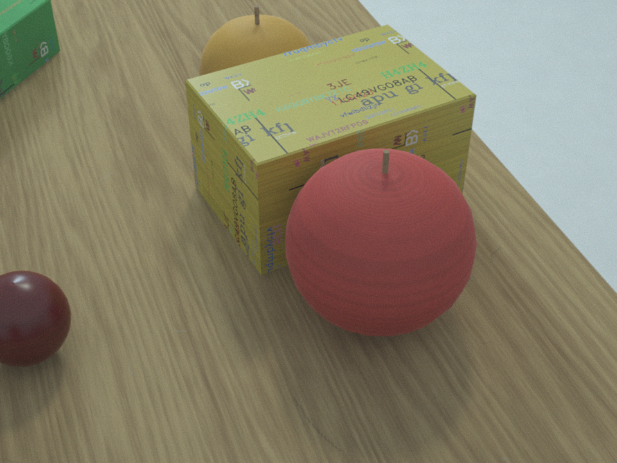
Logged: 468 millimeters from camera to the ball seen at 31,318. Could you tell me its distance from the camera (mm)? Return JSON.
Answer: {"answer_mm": 468}
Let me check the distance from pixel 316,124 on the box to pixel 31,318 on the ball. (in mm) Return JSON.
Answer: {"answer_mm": 185}
